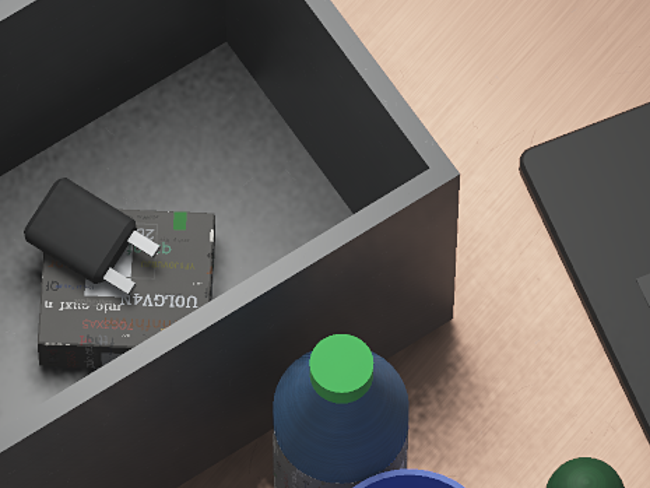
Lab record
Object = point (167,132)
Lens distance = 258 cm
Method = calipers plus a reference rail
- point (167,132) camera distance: 258 cm
